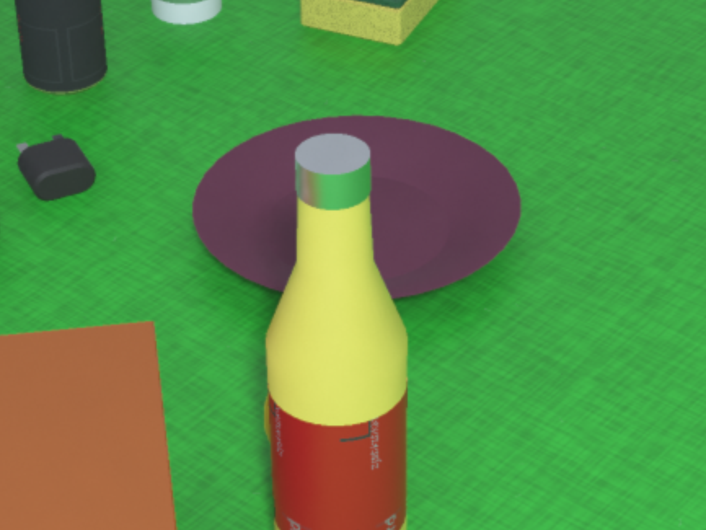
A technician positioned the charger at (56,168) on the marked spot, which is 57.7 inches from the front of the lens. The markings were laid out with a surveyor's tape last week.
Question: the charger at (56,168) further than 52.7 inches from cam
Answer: Yes.

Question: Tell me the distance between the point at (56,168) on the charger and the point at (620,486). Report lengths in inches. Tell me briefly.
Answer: I get 18.6 inches.

